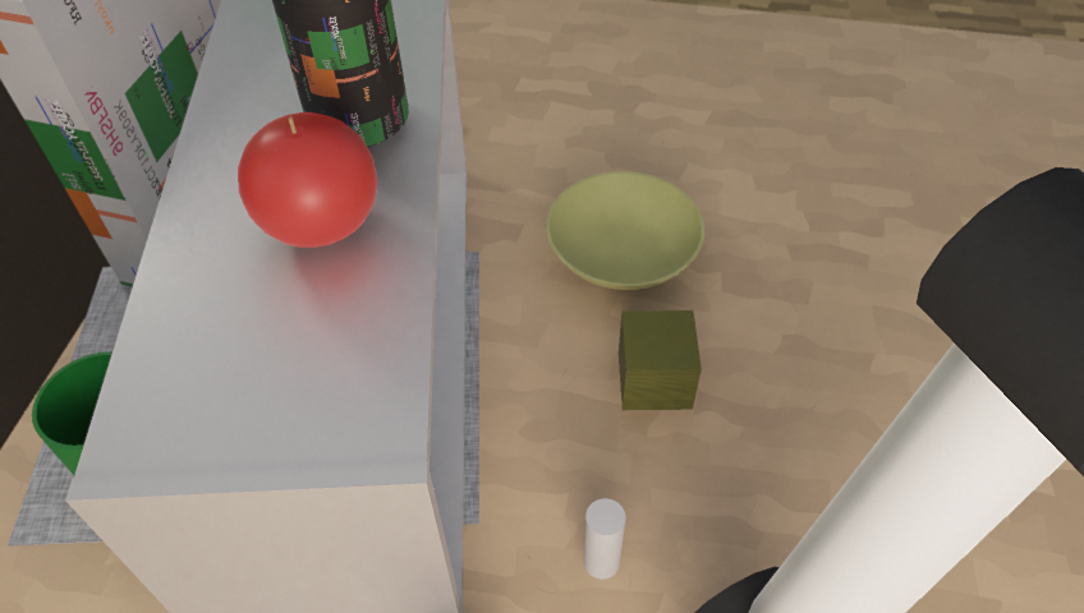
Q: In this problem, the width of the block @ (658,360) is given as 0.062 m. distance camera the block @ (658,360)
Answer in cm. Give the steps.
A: Actual size ≈ 6.2 cm, as given
Opposite edges: (619, 360), (699, 360)
Size in pixels = 699 − 619 = 80 px
Focal length ≈ 910 px
Depth = focal length × actual size ÷ size in pixels = 910 × 6.2 ÷ 80 = 70.5 cm
